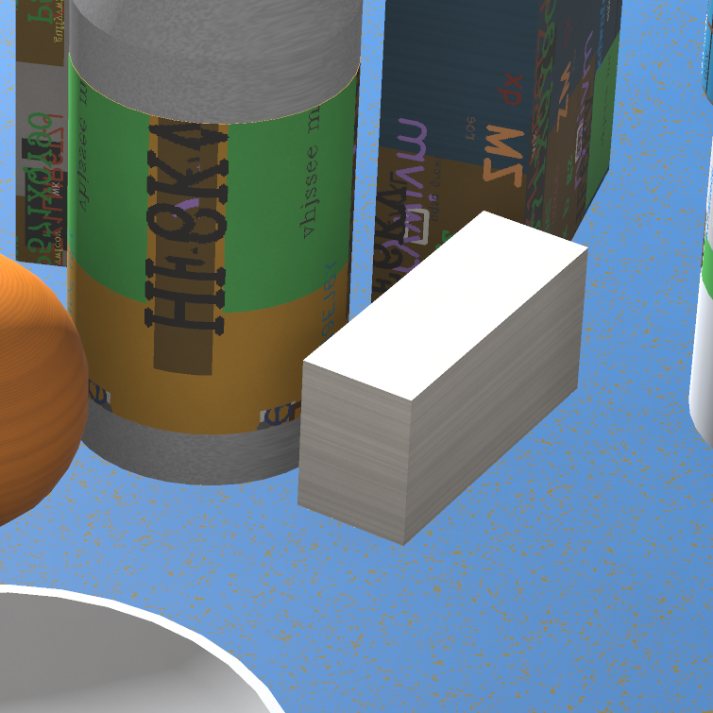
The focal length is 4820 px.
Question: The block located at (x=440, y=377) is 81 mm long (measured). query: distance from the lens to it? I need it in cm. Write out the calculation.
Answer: True size = 8.1 cm (given)
Opposite edges: (298, 503), (581, 245)
Size in the image = sqrt((581 - 298)^2 + (503 - 245)^2) = 383 px
Distance = focal length * true size / size in the image = 4820 * 8.1 / 383 = 101.9 cm
